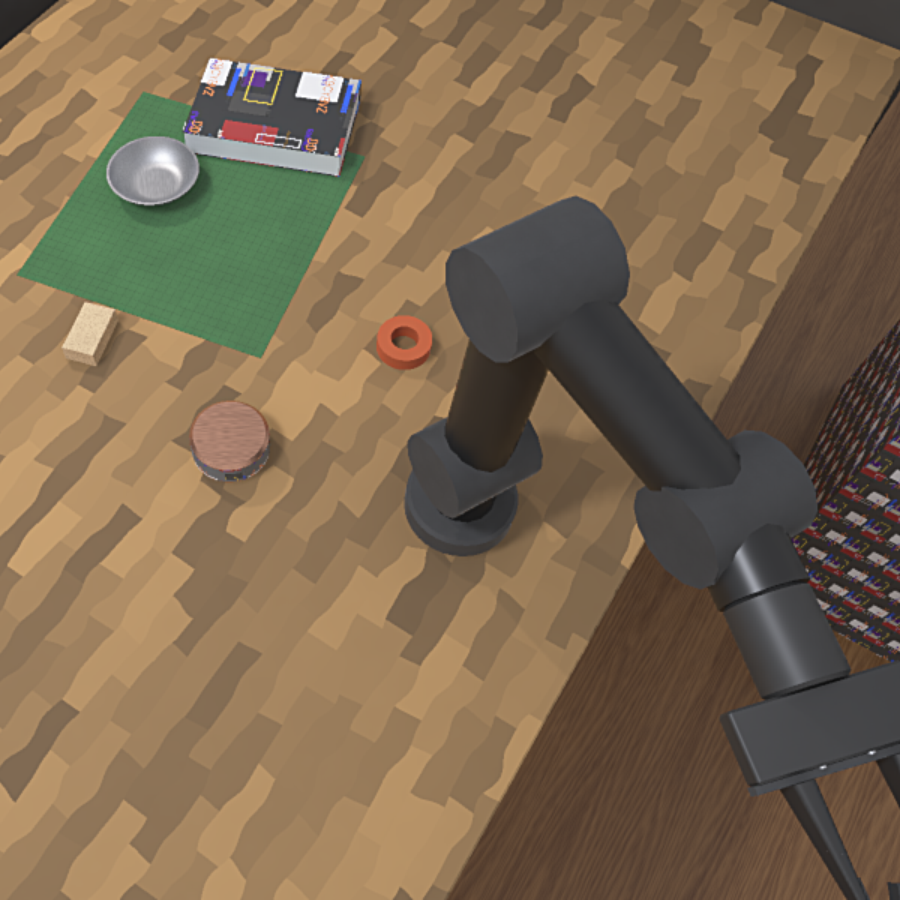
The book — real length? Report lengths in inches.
8.3
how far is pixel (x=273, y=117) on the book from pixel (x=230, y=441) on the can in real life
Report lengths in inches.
18.7
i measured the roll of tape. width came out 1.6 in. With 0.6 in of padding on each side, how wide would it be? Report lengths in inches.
2.8
